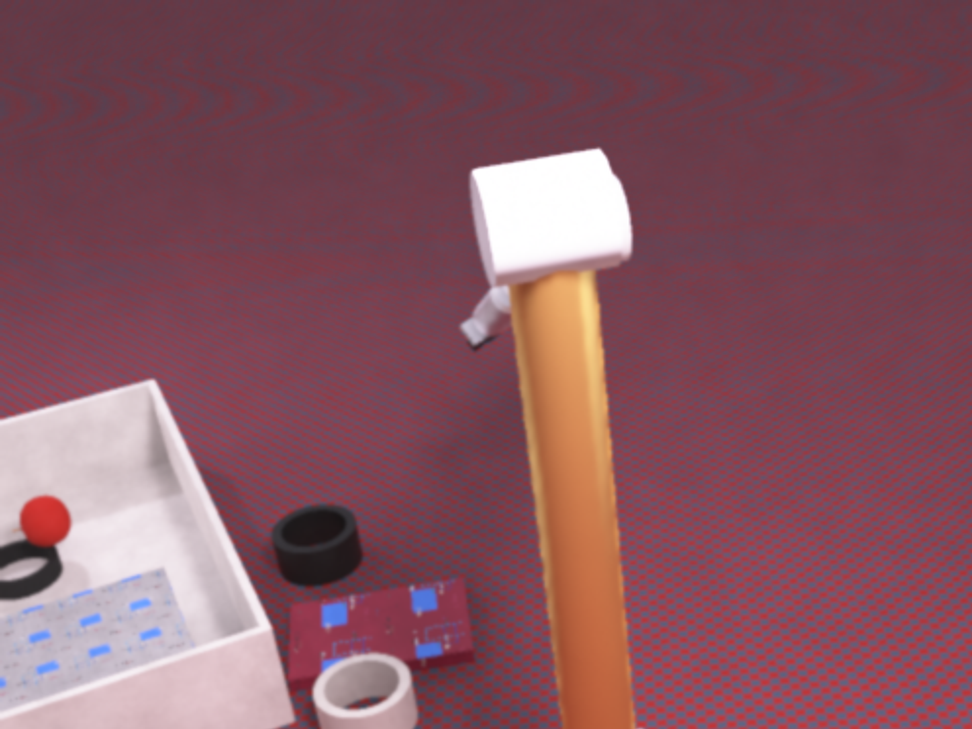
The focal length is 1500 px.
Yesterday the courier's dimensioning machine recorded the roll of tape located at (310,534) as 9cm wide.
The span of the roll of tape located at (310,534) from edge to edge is 9cm.
